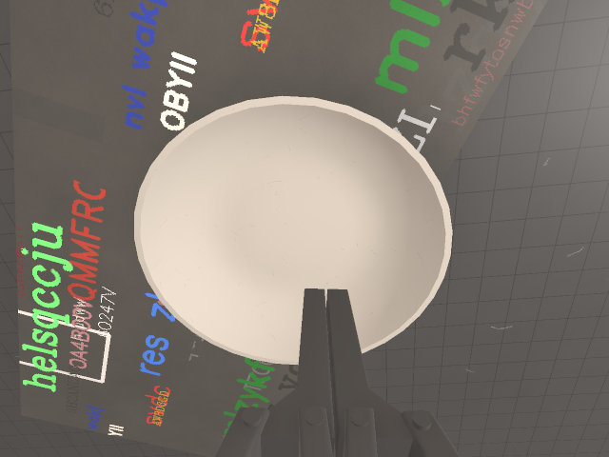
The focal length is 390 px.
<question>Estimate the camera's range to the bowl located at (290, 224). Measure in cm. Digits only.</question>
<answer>21</answer>
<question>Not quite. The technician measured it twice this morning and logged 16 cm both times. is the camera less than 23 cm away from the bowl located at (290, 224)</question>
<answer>yes</answer>
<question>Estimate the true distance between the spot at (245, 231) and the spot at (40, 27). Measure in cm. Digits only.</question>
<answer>10</answer>
